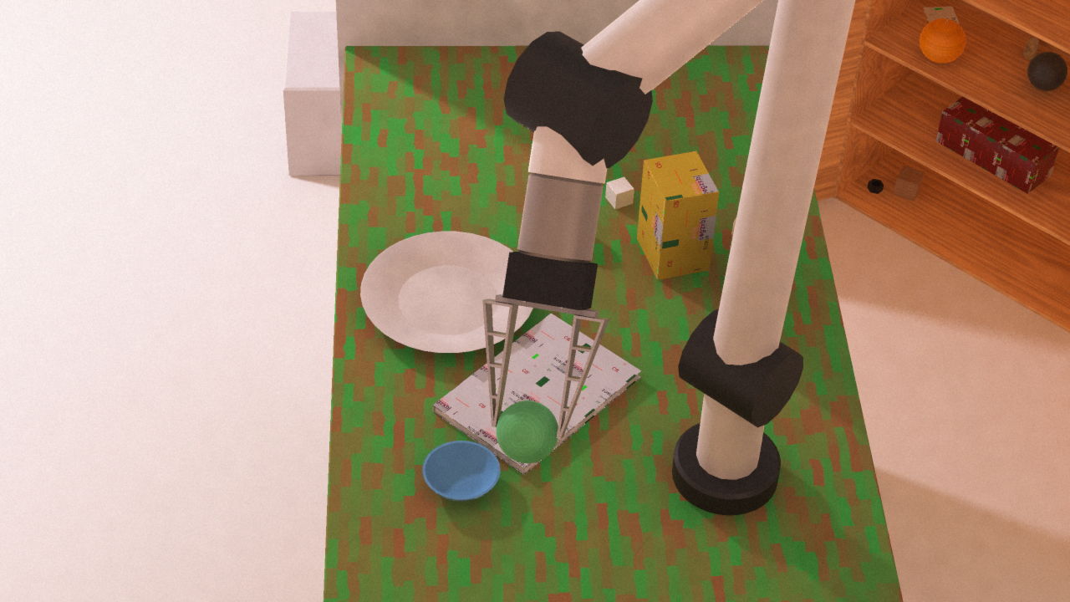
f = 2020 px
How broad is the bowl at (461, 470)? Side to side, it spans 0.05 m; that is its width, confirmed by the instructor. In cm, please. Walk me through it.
Actual span ≈ 5.0 cm (from the question)
Answer: 5.0 cm
